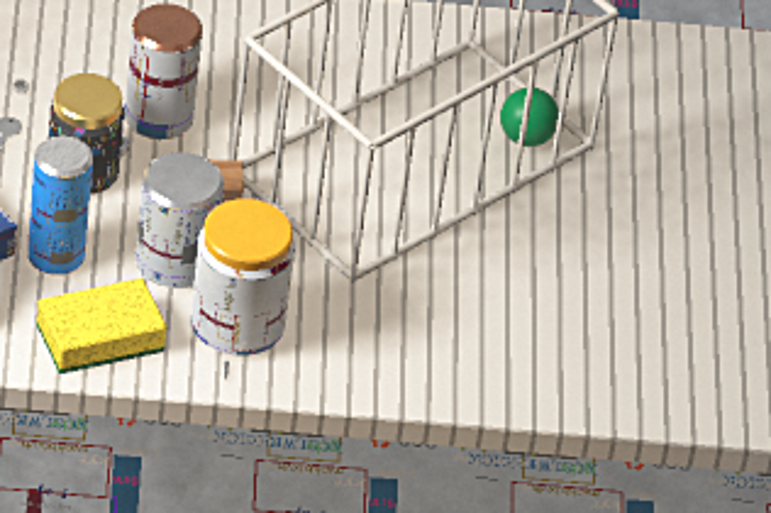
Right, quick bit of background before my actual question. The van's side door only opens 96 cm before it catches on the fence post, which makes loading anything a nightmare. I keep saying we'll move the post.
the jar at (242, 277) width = 8 cm
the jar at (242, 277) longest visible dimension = 14 cm
